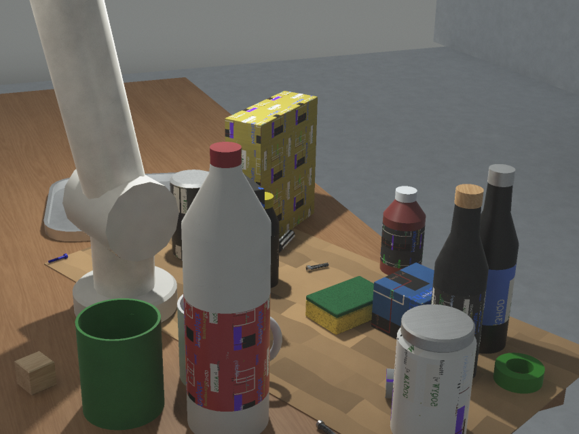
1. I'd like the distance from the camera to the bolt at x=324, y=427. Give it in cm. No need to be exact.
97
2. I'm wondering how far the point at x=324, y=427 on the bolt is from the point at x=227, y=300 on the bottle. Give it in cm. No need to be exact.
19
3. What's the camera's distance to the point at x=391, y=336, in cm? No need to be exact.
114
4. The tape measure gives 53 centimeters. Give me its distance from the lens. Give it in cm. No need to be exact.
53
